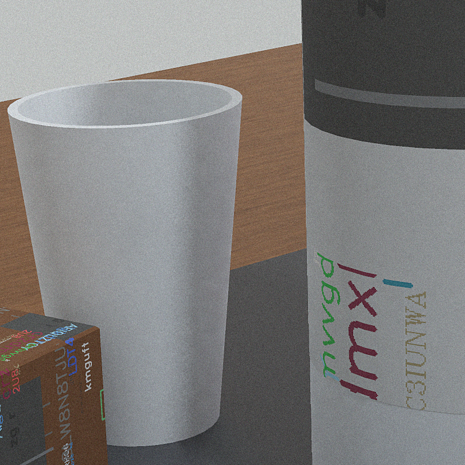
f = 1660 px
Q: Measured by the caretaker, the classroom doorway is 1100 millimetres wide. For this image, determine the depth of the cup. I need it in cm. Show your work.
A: Actual size ≈ 5.7 cm
Edges: (35, 262), (230, 262)
Size in the image = 230 - 35 = 195 px
Depth = focal length × actual size / size in the image = 1660 × 5.7 / 195 = 48.5 cm
